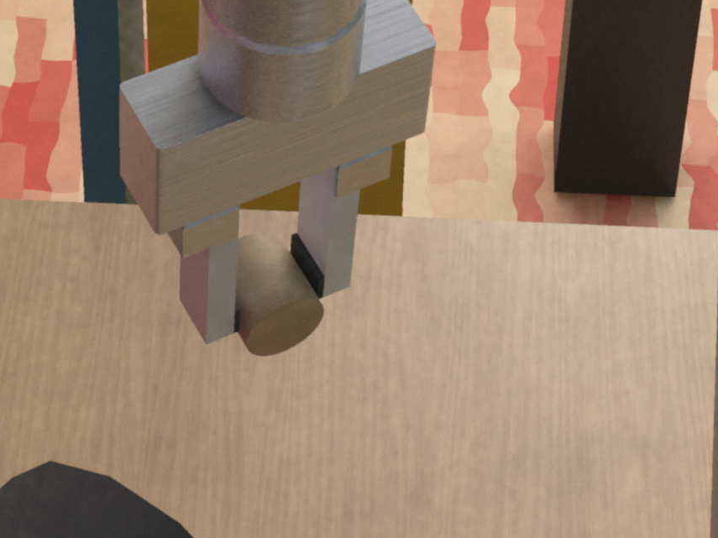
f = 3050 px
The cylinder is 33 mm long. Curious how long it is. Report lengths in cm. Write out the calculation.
Physical span = 3.3 cm (given)
Answer: 3.3 cm
